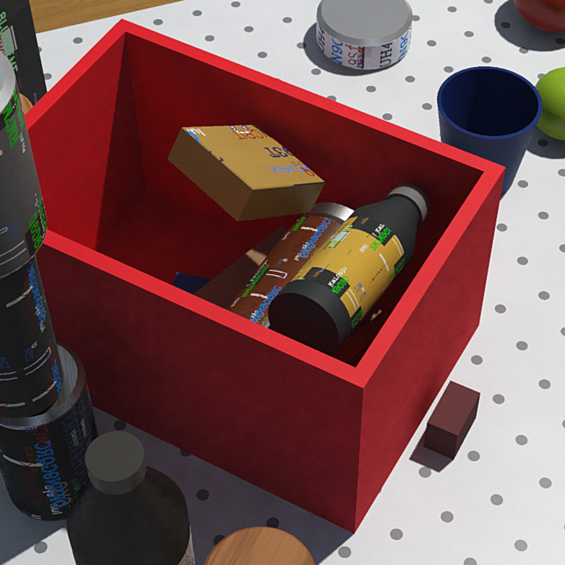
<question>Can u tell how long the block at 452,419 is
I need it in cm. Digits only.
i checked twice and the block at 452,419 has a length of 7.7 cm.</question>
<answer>7.7</answer>
